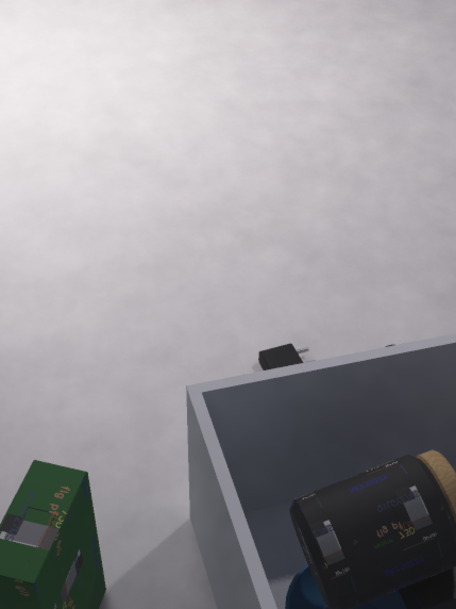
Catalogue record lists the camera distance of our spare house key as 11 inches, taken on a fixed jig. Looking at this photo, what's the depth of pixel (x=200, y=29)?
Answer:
58.1 inches
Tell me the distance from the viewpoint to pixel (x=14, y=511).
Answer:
24.2 inches
